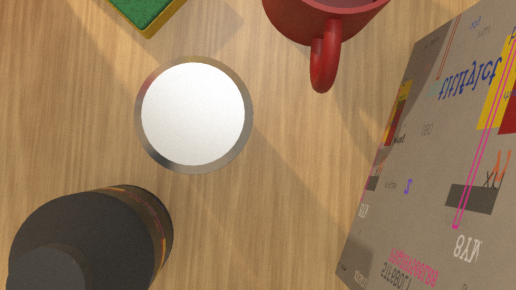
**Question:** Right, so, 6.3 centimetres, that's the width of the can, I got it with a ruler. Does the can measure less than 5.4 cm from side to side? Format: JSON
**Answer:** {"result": false}

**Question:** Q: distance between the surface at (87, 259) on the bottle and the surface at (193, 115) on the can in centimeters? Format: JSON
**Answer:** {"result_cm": 9}

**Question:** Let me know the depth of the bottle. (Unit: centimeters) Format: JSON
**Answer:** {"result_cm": 29.3}

